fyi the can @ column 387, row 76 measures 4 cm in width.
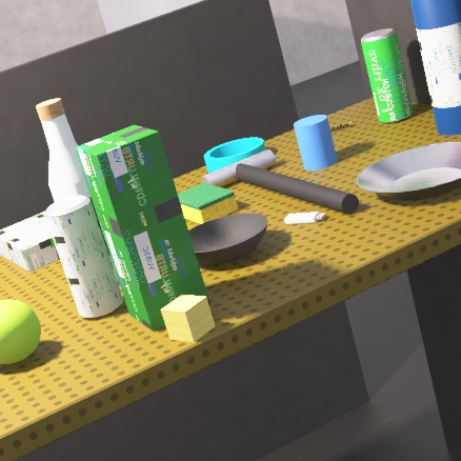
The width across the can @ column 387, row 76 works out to 4 cm.
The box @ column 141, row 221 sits 85 cm from the camera.
